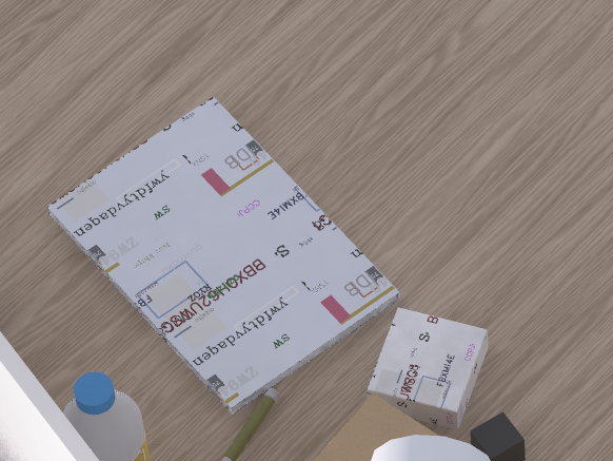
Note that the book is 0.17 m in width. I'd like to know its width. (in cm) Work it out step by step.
Actual size ≈ 17.0 cm (from the question)
Answer: 17.0 cm
